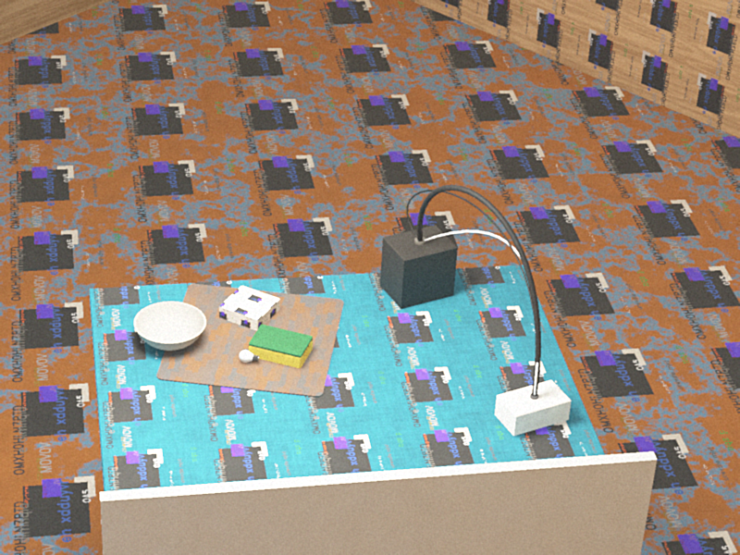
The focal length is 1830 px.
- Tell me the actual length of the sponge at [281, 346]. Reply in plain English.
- Around 0.11 m, longest side.
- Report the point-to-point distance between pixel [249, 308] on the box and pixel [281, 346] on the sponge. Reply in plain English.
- Straight line: 0.14 m.
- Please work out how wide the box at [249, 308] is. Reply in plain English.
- roughly 0.1 m
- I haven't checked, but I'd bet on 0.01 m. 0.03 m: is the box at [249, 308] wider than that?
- Yes.
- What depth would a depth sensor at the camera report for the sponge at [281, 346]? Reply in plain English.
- About 3.41 m.
